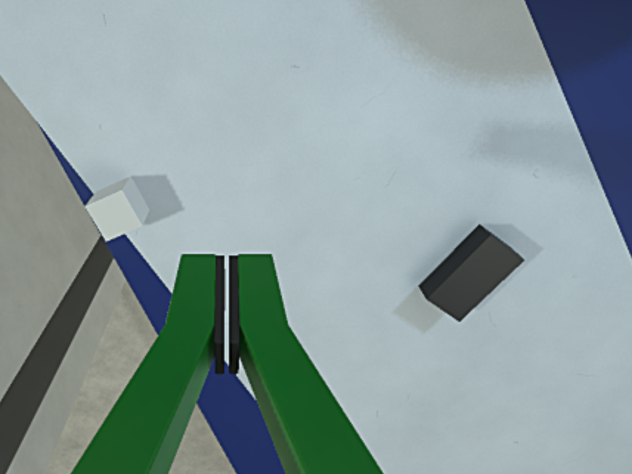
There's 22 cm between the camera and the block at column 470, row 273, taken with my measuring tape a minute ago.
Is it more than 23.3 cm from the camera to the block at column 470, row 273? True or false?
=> False.
